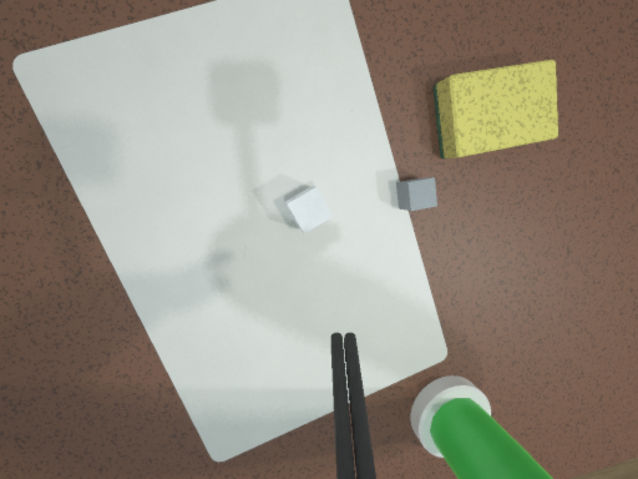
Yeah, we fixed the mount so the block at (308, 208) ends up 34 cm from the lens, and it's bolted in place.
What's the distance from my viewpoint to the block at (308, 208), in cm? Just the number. 34
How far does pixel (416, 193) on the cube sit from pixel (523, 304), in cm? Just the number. 24.7
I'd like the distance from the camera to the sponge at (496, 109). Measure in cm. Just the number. 36.4
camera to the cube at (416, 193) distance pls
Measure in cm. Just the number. 36.4
